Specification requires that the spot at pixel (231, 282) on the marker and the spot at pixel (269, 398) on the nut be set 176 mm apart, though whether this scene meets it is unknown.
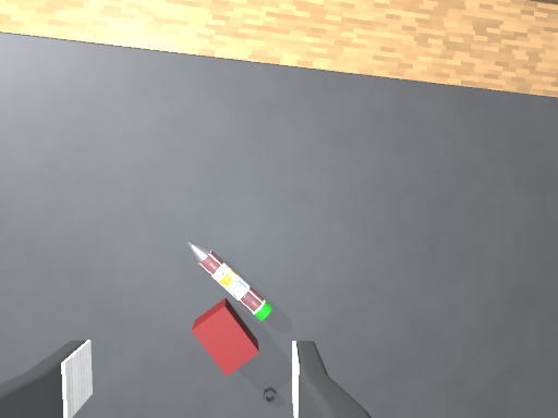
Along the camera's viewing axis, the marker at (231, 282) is 347 mm out.
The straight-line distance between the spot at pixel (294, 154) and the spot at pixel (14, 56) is 285 mm.
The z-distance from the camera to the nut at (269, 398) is 373 mm.
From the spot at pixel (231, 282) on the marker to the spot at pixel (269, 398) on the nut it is 137 mm.
